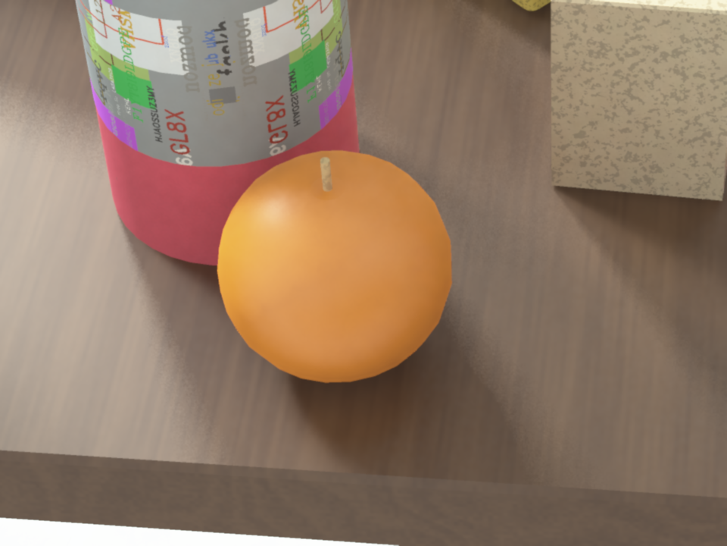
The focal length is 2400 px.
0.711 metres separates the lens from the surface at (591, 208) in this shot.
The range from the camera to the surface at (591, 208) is 0.711 metres.
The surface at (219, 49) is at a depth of 0.644 metres.
